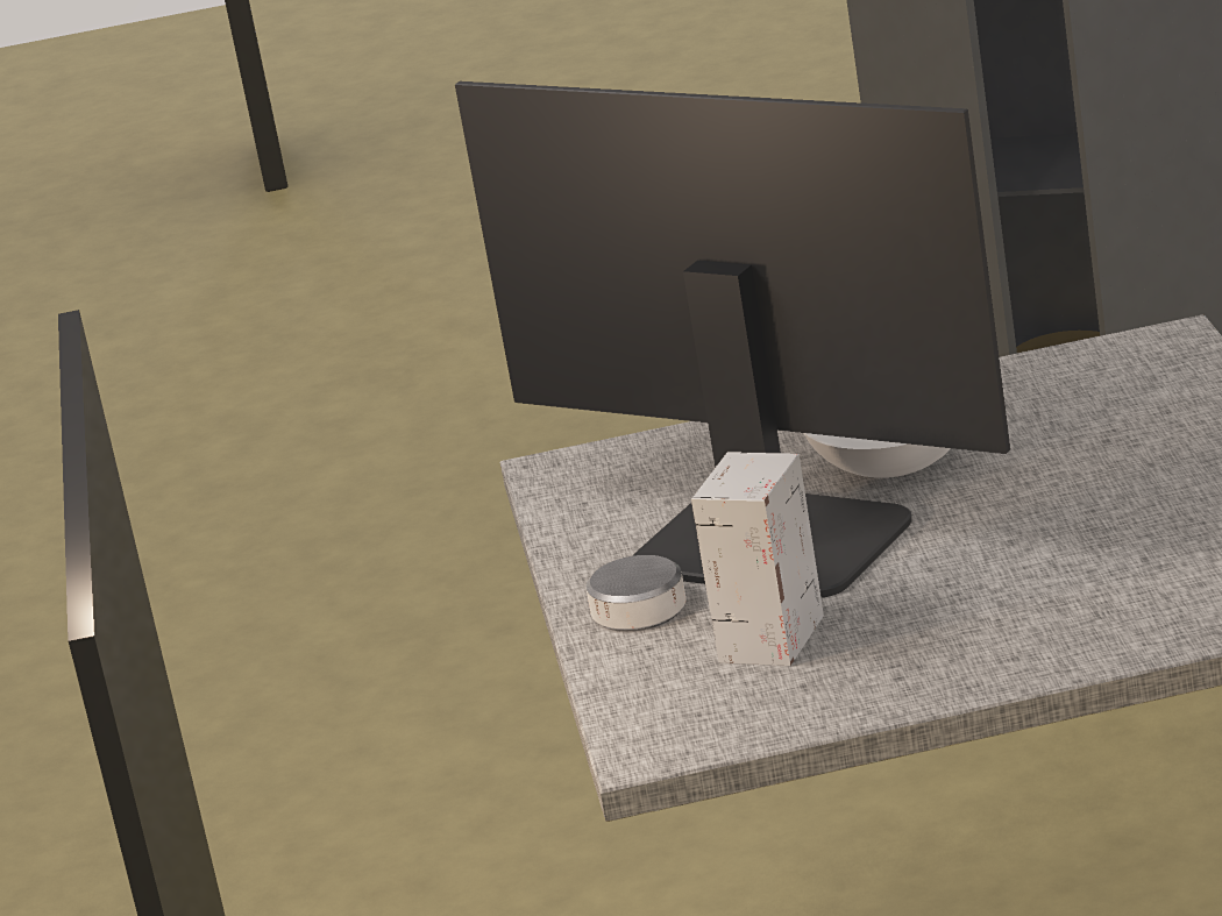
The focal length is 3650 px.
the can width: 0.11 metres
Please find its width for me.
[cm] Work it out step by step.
Real size ~ 11.0 cm (given)
So the width is 11.0 cm.
